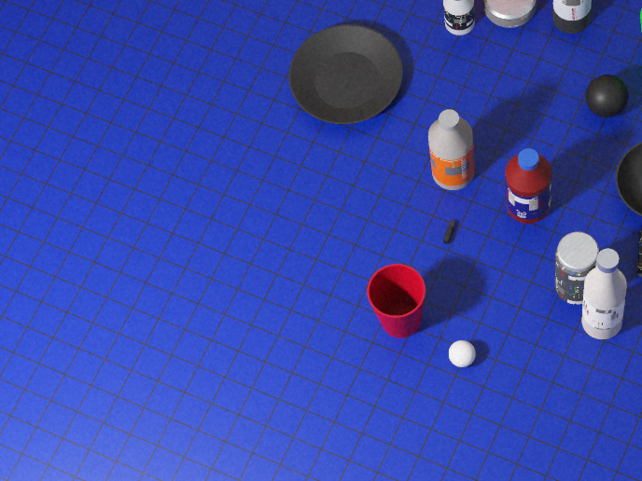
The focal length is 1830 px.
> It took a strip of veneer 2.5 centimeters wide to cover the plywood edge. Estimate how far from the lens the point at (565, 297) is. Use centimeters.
~272 cm
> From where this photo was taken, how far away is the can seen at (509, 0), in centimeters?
~292 cm
